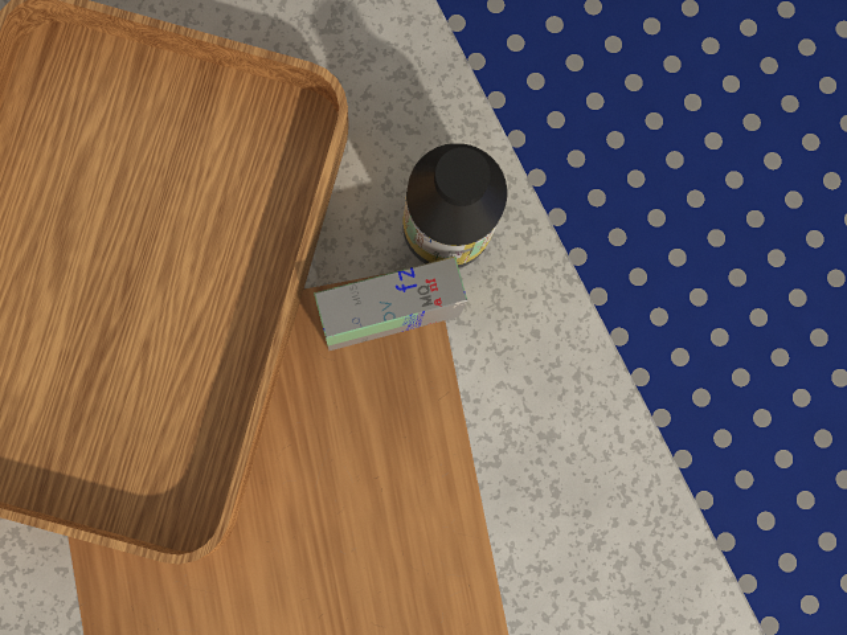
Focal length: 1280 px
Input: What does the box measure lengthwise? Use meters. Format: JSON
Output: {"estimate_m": 0.085}
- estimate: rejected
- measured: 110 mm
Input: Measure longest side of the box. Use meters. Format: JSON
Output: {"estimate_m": 0.11}
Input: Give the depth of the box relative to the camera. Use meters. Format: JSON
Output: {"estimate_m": 0.978}
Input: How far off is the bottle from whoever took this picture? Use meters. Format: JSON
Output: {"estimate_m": 0.916}
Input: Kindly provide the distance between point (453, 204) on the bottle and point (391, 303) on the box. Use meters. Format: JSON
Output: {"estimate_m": 0.104}
